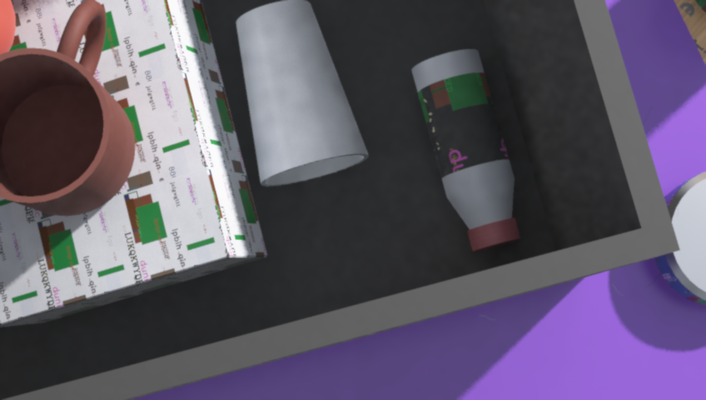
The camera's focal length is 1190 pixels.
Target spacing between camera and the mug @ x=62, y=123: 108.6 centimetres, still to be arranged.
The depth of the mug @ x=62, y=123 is 66.2 centimetres.
